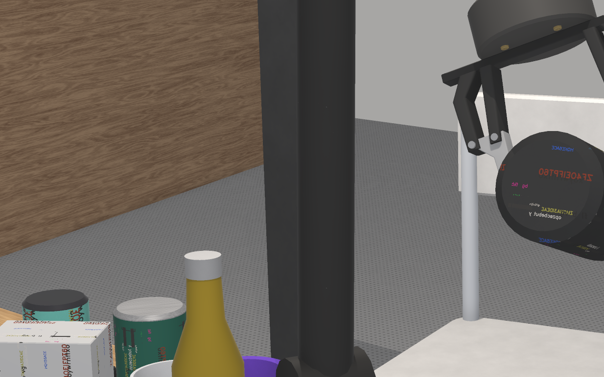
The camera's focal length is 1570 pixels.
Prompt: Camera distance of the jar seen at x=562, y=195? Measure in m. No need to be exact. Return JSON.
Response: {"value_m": 0.85}

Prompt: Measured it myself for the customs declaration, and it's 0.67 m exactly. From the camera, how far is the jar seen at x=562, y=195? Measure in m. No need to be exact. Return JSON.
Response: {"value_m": 0.67}

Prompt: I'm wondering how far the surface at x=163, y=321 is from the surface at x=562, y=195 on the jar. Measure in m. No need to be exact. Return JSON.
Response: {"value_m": 0.58}

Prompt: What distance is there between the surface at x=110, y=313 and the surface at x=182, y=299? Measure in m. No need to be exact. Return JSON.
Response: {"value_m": 0.18}

